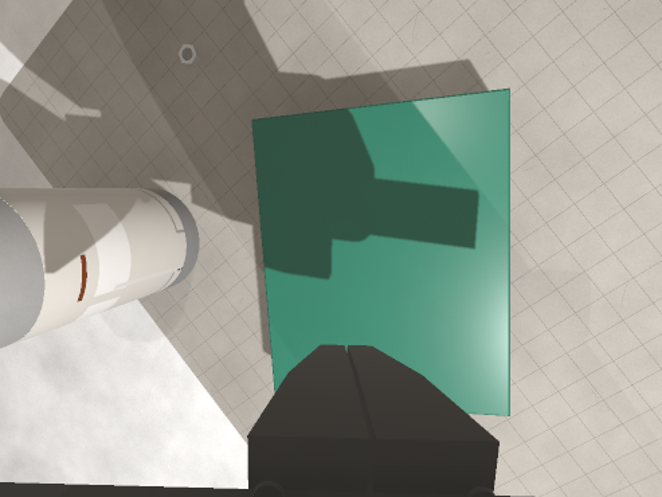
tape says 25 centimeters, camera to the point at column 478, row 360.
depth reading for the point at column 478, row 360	25 centimeters
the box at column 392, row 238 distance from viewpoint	25 centimeters
